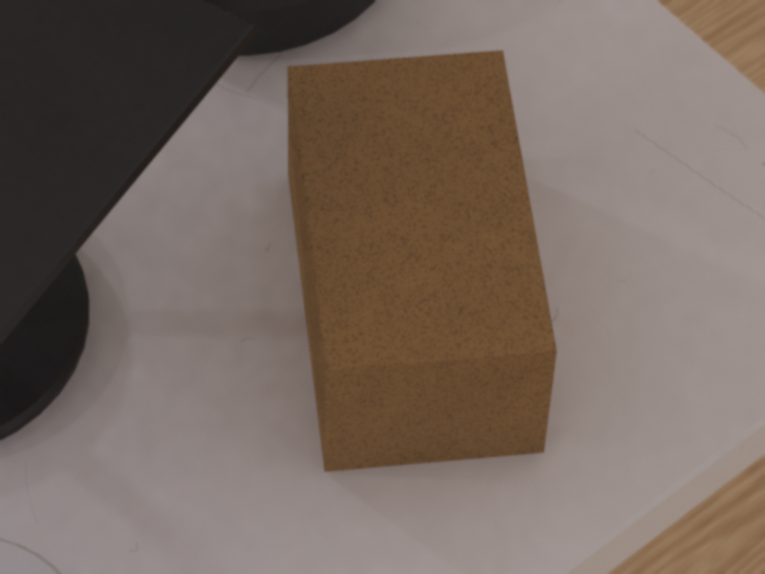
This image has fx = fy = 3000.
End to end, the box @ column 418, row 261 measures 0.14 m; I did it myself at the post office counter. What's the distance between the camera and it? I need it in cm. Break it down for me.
Actual size ≈ 14.0 cm, as given
Edge pixels: (397, 58), (446, 460)
Size in pixels = √((446 - 397)² + (460 - 58)²) = 405 px
Depth = focal length · actual size / size in pixels = 3000 · 14.0 / 405 = 103.7 cm
